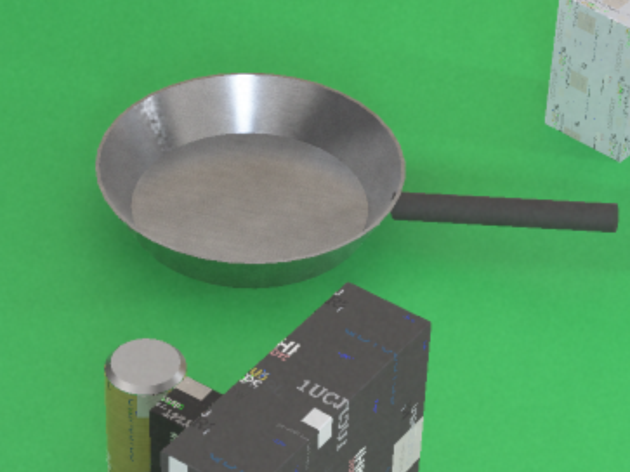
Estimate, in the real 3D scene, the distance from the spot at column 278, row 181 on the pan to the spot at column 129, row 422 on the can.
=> 0.4 metres
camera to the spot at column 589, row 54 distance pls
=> 1.9 metres
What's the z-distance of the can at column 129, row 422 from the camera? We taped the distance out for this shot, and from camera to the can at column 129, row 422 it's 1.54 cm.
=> That 1.54 cm doesn't fit this picture. I'd estimate 1.54 metres.
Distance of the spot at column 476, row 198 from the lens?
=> 1.81 metres
